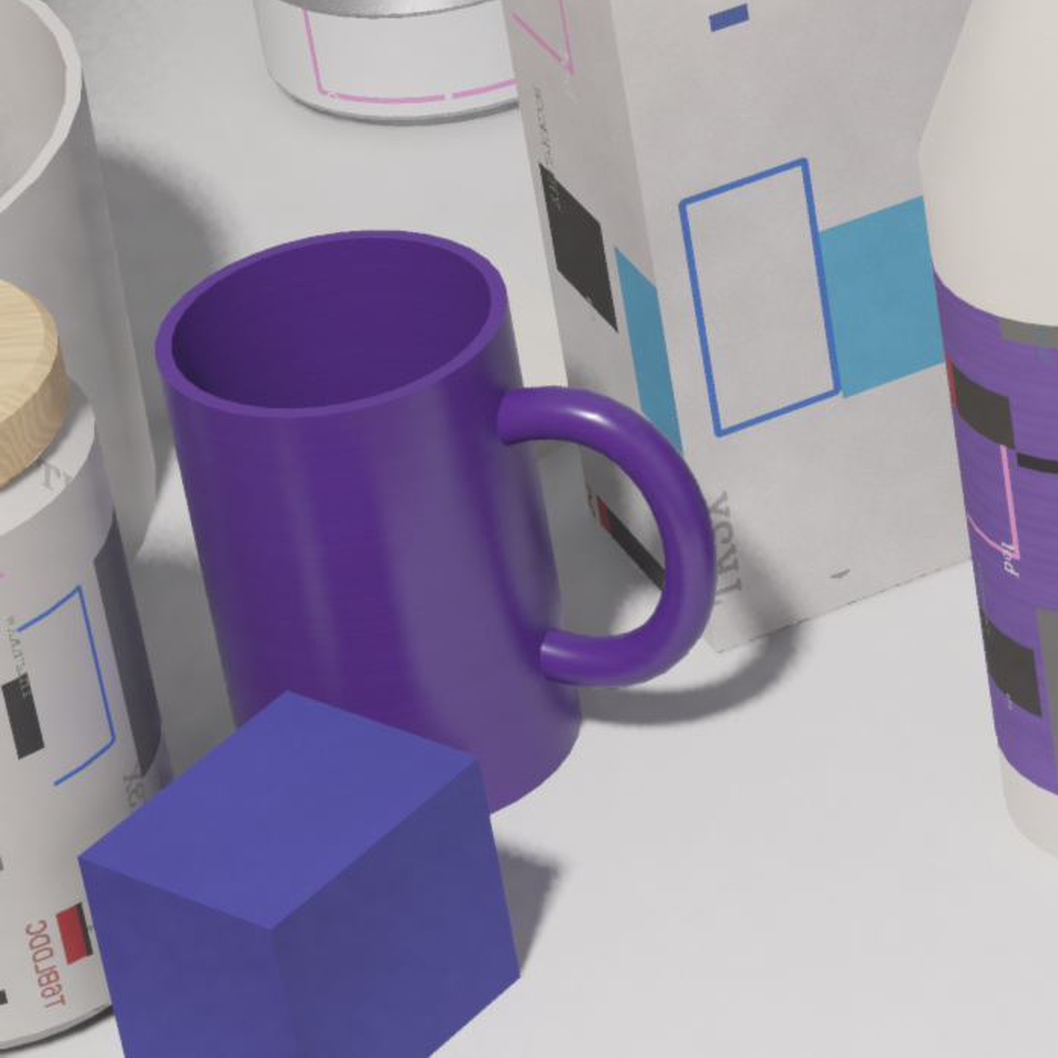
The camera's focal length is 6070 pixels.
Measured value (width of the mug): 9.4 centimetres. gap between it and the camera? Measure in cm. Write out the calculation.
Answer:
Actual span ≈ 9.4 cm (as stated)
Opposite edges: (200, 568), (687, 464)
Span in pixels = √((687 - 200)² + (568 - 464)²) = 498 px
Distance from the camera = focal length × actual span / span in pixels = 6070 × 9.4 / 498 = 114.6 cm
